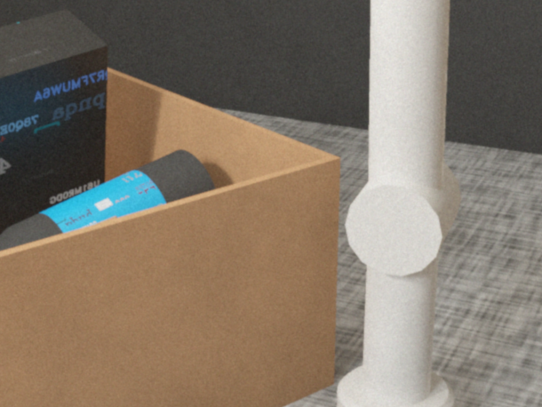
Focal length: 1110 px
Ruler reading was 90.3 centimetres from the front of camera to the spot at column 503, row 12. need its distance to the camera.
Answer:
90.3 centimetres
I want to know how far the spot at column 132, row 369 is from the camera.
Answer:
50 centimetres
